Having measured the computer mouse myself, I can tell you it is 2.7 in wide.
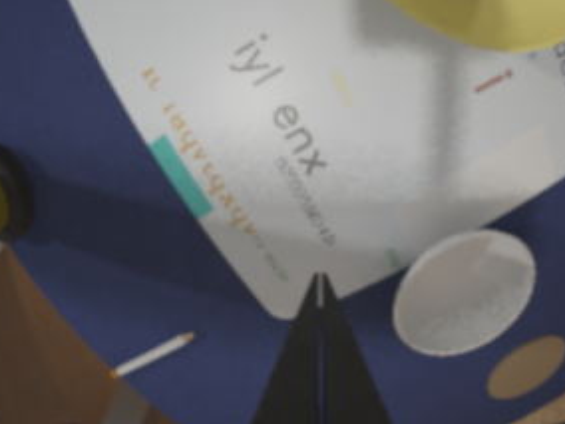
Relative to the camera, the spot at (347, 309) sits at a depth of 10.2 in.
